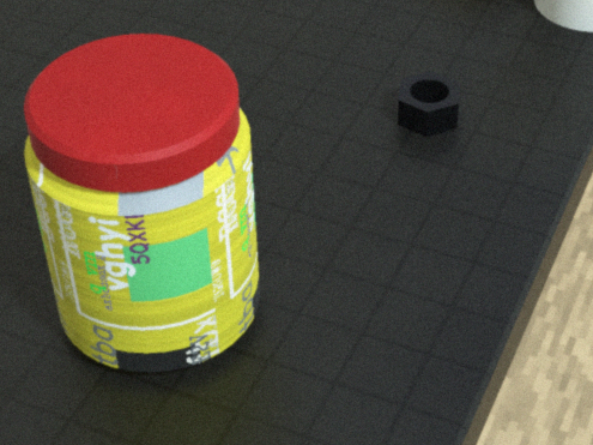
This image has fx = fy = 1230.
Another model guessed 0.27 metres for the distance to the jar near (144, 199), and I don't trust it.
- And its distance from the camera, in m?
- 0.375 m.
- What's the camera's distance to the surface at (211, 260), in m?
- 0.4 m.
